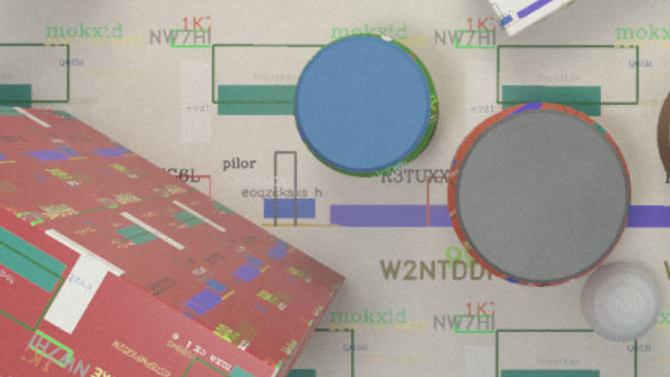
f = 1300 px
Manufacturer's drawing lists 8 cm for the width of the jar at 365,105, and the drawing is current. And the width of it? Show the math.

True span ≈ 8.0 cm, as given
No estimate is needed, so the answer is 8.0 cm.
